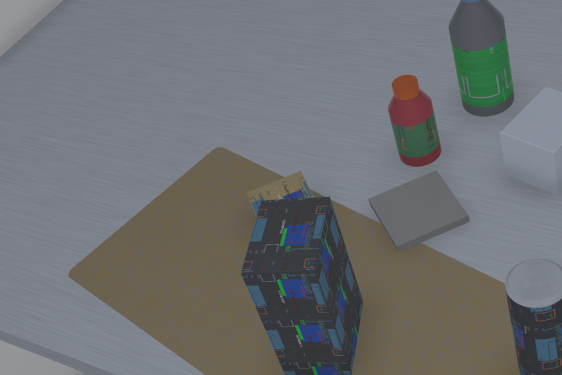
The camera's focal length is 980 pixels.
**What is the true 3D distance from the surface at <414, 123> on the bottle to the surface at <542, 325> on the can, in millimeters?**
355mm

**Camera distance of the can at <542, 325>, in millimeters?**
810mm

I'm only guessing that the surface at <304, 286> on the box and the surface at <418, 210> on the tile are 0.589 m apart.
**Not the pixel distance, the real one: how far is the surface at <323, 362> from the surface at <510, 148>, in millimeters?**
320mm

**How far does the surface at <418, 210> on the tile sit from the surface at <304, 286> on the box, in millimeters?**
254mm

